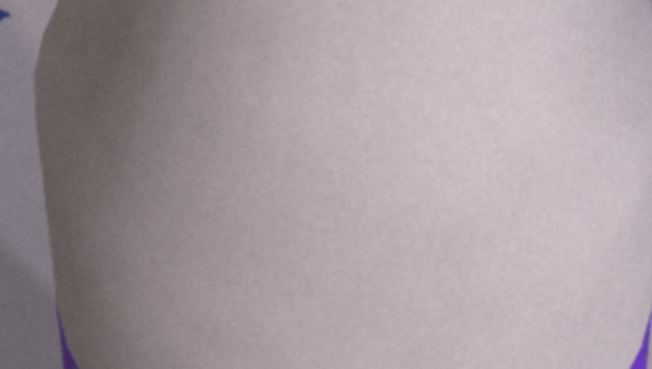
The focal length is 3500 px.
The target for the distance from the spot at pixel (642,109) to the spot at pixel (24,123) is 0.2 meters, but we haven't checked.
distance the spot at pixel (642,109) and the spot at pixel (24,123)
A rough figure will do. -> 0.27 meters
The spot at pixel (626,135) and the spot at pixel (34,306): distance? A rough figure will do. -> 0.25 meters
